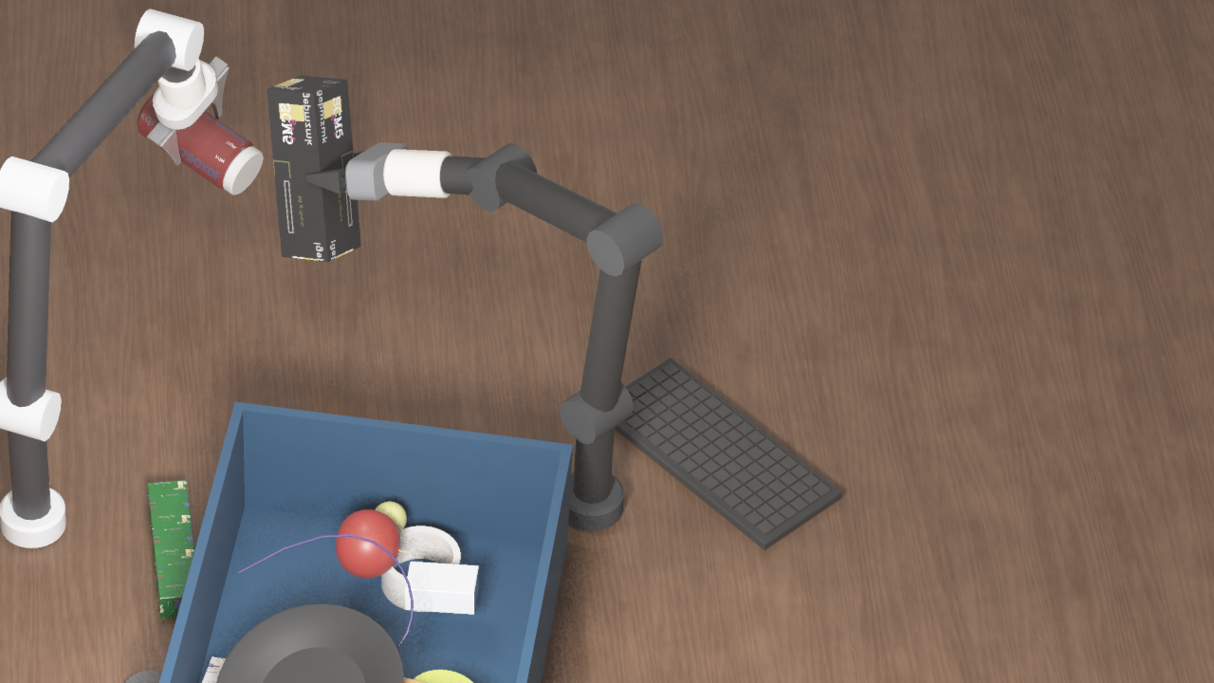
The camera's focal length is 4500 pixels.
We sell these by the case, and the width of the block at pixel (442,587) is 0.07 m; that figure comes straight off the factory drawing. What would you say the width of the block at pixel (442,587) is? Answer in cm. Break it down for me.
Actual span = 7.0 cm, as given
There's nothing to calculate: the width is 7.0 cm.
